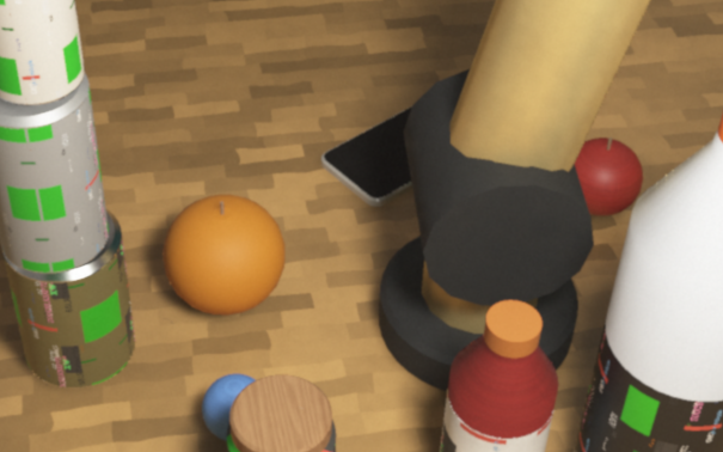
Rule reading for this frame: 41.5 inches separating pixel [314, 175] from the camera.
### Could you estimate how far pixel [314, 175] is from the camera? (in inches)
41.5 inches

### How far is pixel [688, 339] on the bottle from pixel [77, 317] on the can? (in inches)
15.3 inches

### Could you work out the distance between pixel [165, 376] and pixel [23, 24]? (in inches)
12 inches

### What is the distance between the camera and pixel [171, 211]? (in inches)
40.1 inches

